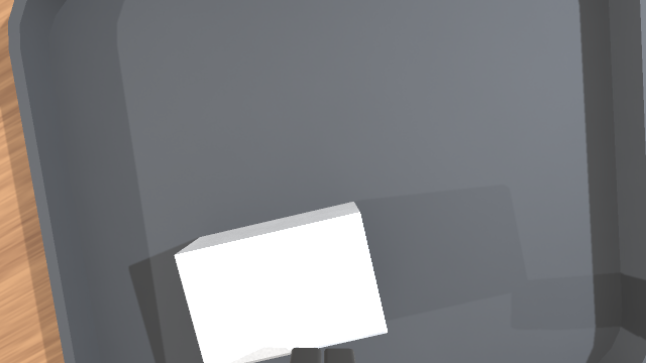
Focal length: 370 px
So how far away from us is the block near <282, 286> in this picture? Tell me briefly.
3.9 inches.
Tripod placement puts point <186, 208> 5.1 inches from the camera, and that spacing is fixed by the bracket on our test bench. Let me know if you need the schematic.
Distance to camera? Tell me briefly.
Using the given value, 5.1 inches.
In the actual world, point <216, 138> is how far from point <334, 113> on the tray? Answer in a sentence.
I get 1.6 inches.
